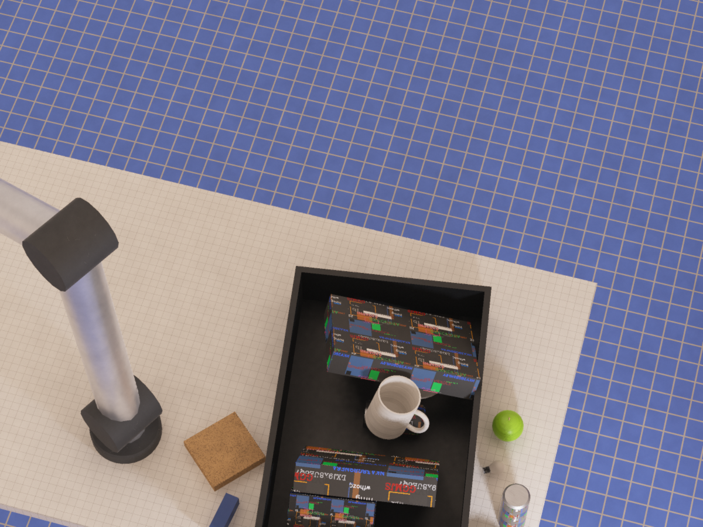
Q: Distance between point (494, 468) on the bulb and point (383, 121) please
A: 1.41 m.
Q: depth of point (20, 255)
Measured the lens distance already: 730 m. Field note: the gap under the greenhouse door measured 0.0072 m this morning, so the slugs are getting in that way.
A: Roughly 3.94 m. The 730 m figure must have the wrong number or unit.
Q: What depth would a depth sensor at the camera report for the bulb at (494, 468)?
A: 3.68 m.
